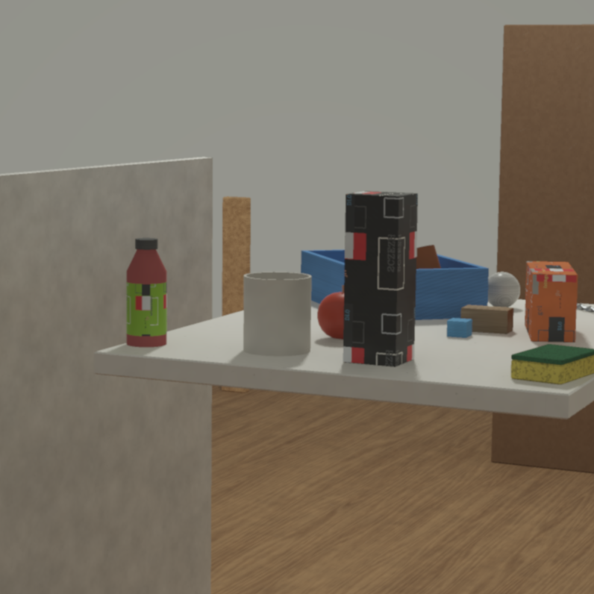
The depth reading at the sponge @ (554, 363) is 2 metres.
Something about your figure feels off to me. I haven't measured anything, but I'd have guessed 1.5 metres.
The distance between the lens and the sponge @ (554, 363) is 2 metres.
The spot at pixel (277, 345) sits 2.1 metres from the camera.
